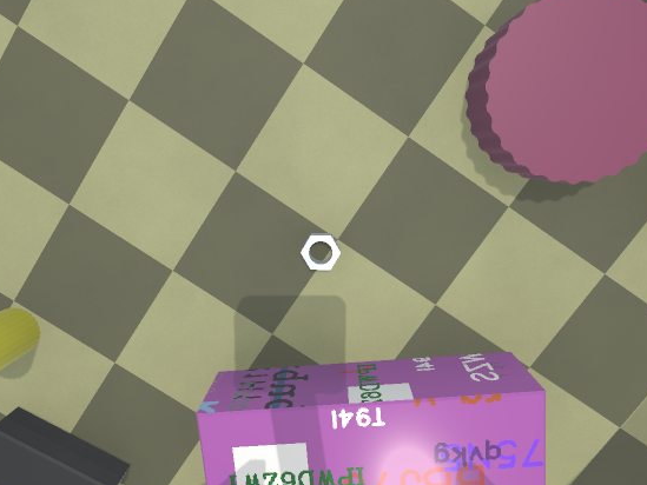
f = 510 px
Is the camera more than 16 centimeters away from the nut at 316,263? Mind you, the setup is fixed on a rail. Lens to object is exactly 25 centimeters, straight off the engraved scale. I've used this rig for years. Yep
